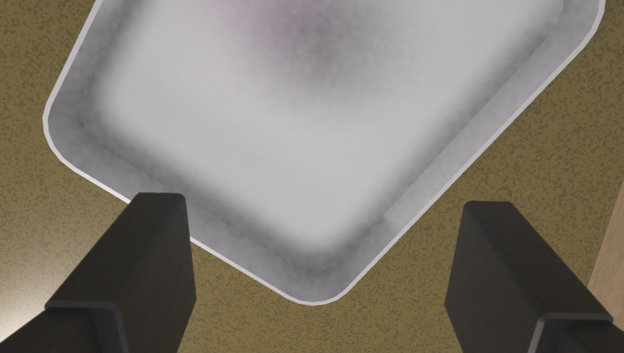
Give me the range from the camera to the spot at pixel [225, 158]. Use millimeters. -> 207 mm
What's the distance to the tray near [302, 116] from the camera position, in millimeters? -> 197 mm
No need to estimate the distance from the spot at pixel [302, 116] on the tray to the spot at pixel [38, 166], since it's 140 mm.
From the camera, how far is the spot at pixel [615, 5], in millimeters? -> 183 mm
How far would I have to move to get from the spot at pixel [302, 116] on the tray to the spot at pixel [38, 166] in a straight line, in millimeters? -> 140 mm
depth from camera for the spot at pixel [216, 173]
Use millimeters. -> 216 mm
